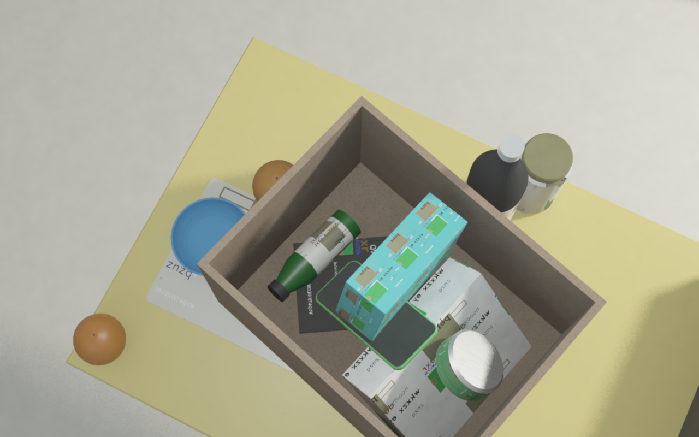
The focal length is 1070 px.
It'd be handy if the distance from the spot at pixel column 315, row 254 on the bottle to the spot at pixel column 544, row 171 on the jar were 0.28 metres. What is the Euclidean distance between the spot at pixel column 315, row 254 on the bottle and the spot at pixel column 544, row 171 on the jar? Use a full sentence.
The segment joining the spot at pixel column 315, row 254 on the bottle and the spot at pixel column 544, row 171 on the jar has a length of 0.32 metres.
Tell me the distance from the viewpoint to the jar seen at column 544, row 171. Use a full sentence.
In camera coordinates, the jar seen at column 544, row 171 has a depth of 1.41 metres.
